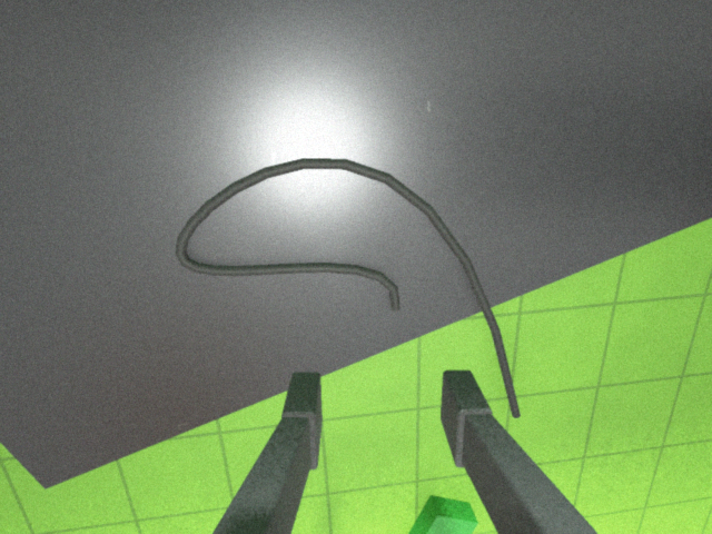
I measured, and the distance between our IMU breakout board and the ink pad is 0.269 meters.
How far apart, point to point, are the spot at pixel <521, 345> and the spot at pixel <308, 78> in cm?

I'd say 18 cm.

